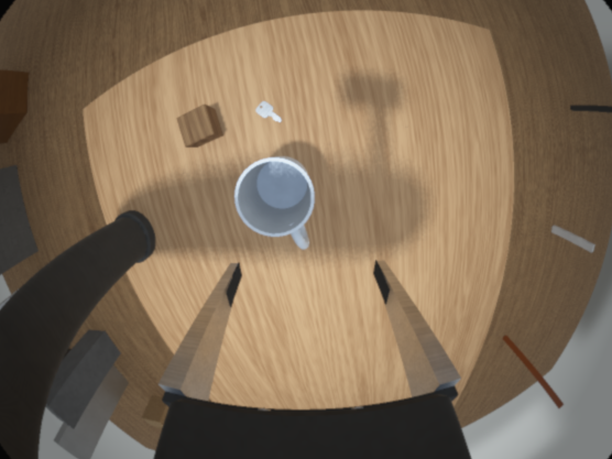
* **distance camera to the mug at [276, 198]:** 315 mm.
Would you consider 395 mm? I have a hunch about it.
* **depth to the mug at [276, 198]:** 315 mm.
